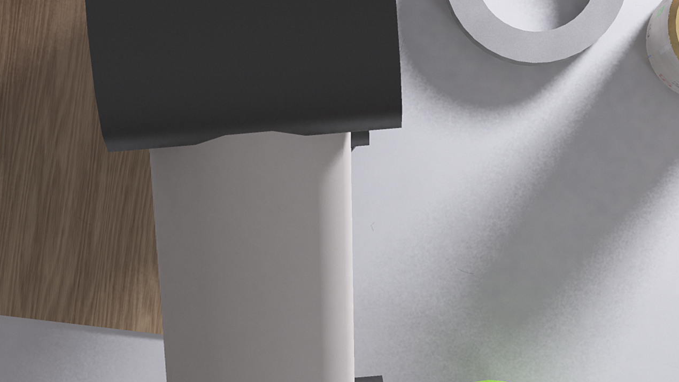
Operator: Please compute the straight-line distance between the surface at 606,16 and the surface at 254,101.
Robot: 0.698 m.
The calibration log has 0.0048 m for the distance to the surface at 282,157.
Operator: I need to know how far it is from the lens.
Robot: 0.0048 m can't be right. It looks like about 0.943 m.
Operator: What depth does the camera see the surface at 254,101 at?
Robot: 0.912 m.
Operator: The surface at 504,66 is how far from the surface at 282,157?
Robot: 0.673 m.
